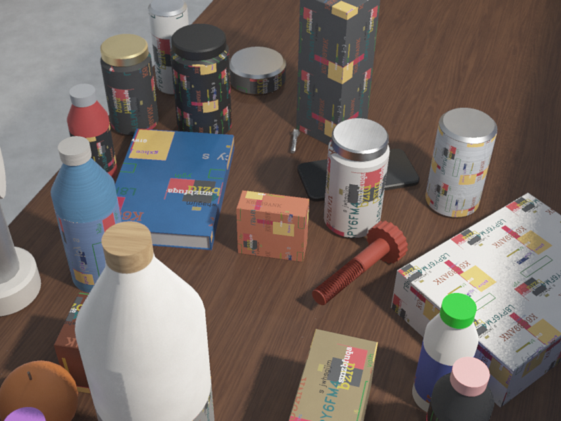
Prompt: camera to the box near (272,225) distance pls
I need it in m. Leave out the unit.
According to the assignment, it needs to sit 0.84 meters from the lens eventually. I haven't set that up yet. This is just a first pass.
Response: 0.86

